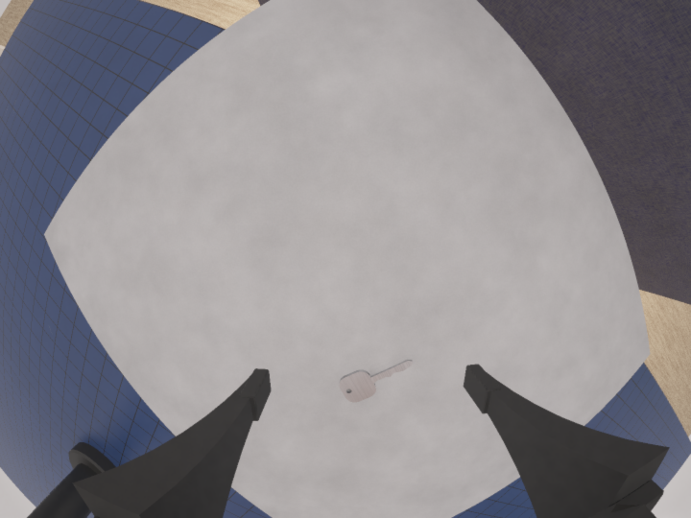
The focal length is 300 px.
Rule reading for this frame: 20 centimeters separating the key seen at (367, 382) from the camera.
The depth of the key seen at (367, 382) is 20 centimeters.
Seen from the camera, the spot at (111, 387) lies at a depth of 21 centimeters.
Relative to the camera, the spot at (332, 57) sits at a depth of 18 centimeters.
